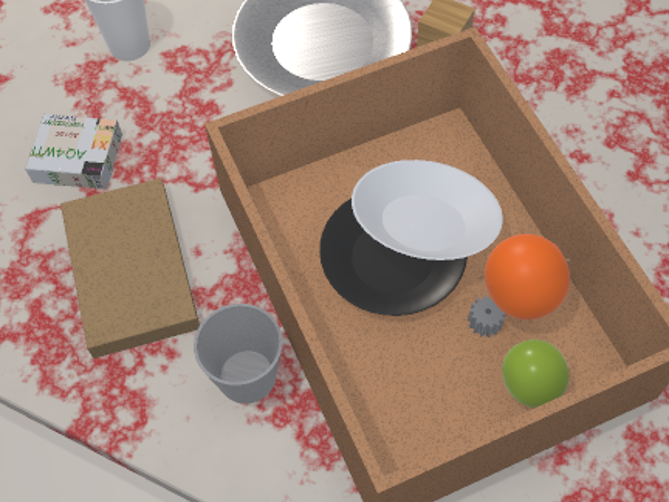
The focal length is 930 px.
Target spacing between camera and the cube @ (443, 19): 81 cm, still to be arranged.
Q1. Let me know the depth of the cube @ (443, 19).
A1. 107.5 cm

